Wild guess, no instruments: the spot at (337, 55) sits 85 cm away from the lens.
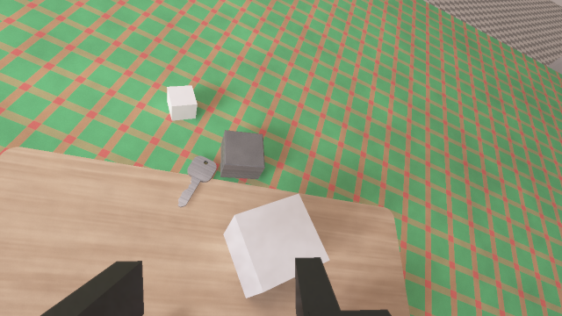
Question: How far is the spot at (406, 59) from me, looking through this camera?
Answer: 48.1 cm

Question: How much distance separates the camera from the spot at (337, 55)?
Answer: 42.8 cm

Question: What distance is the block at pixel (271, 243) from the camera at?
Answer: 20.9 cm

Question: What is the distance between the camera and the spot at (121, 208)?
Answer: 24.1 cm

